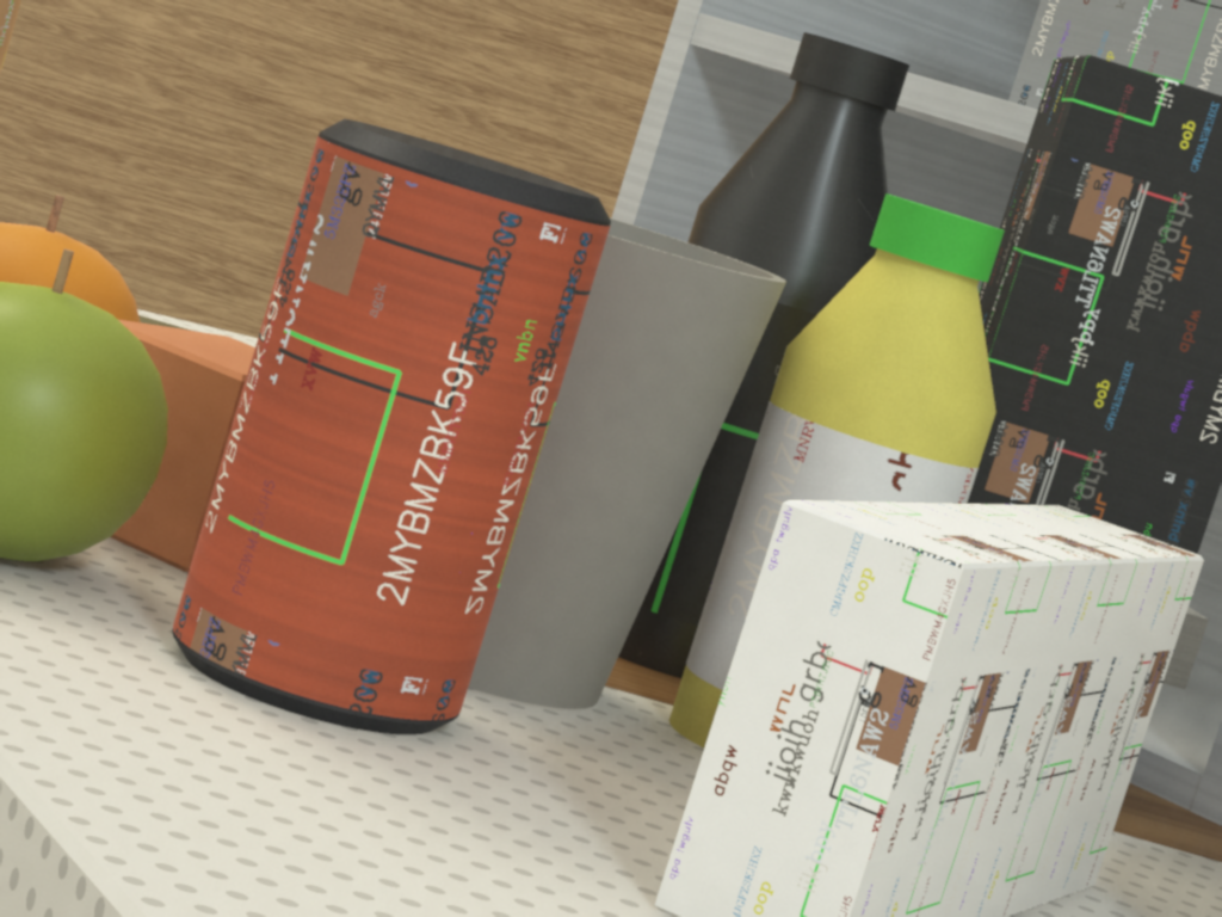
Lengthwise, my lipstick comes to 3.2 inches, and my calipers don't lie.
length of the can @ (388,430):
4.9 inches
